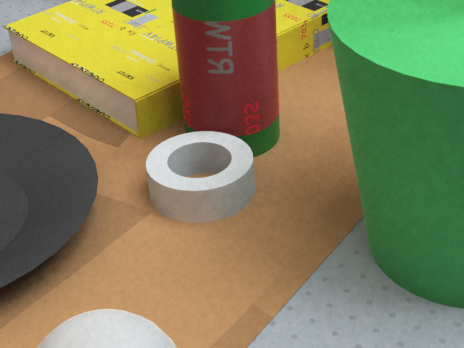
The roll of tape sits 42 cm from the camera.
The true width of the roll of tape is 5.2 cm.
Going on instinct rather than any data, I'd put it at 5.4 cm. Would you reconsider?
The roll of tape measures 5.2 cm across.
